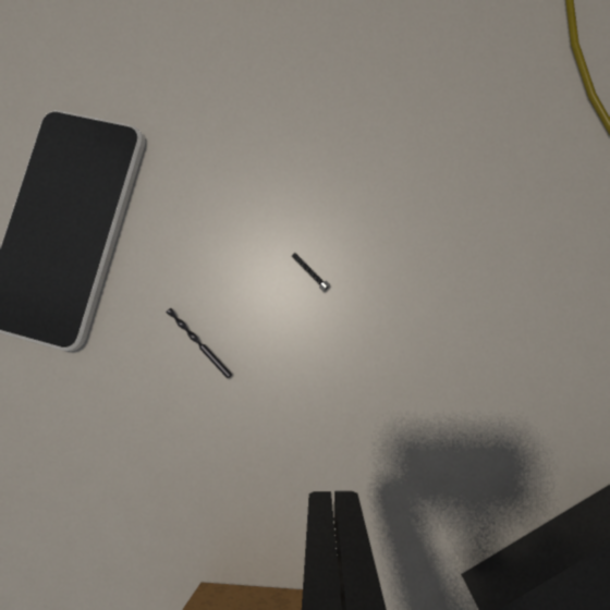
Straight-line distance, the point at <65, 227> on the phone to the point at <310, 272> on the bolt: 16.1 centimetres.
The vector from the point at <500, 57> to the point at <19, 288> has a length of 33.7 centimetres.
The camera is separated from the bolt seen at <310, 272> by 27.5 centimetres.
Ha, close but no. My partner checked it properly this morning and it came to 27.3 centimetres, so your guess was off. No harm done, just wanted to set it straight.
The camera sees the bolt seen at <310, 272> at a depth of 27.3 centimetres.
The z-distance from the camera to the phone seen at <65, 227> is 28.9 centimetres.
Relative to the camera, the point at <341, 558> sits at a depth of 11.1 centimetres.
